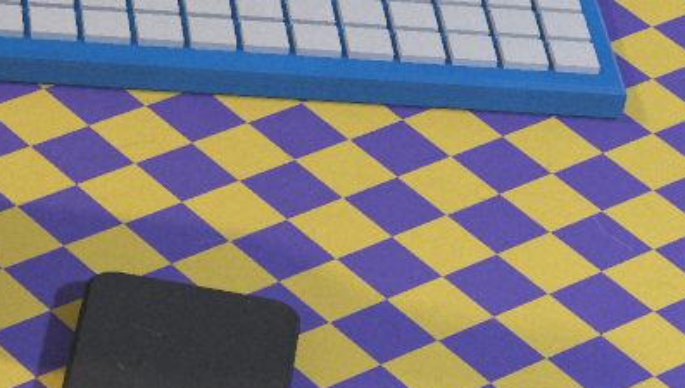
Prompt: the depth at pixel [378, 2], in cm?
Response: 141

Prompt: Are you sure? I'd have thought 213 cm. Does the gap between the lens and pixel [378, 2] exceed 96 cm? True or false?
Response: true

